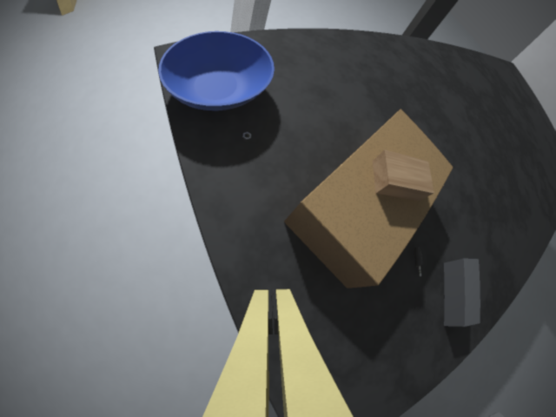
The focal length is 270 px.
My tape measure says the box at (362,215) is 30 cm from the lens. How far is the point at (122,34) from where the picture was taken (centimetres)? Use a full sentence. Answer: The camera is separated from the point at (122,34) by 171.8 cm.
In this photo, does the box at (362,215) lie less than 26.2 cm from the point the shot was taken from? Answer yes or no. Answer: No.
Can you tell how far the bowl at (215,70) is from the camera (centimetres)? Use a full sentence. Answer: Measured from the camera, the bowl at (215,70) is 41.9 cm away.
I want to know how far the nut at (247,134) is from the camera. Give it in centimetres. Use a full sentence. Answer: The distance between the lens and the nut at (247,134) is 39.1 cm.
